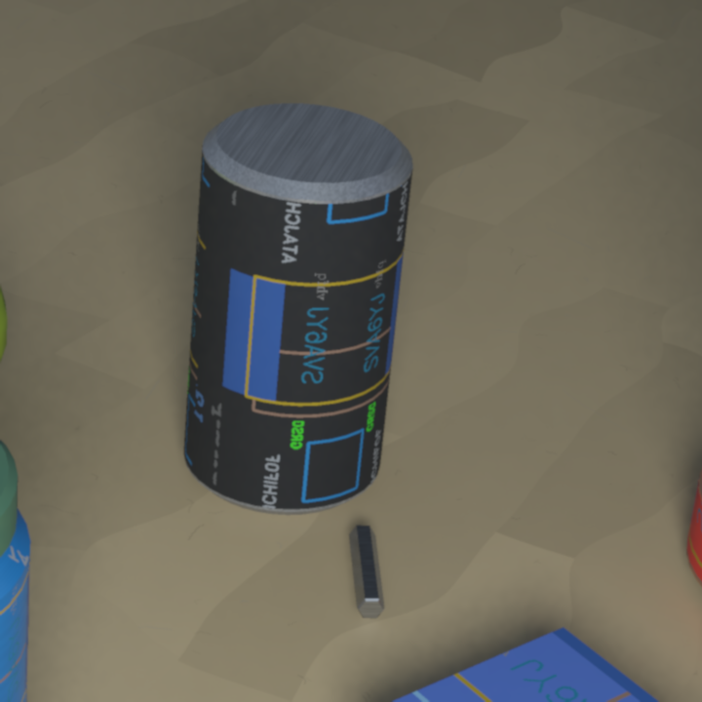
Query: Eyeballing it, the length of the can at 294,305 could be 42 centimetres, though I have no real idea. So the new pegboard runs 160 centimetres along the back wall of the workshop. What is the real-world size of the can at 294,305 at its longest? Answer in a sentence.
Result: The longest visible dimension of the can at 294,305 is 13.4 centimetres.
